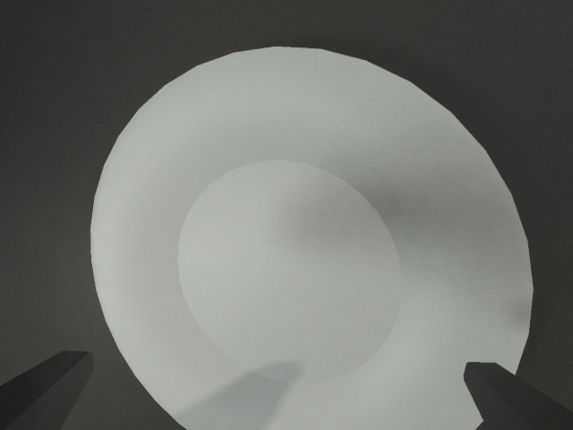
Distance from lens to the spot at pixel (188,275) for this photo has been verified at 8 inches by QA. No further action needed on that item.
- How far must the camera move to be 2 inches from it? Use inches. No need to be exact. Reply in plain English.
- That comes to 6 inches.
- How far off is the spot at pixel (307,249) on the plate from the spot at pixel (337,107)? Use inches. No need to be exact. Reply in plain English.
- I get 3 inches.
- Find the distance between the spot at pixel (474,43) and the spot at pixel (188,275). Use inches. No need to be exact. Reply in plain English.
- Straight line: 7 inches.
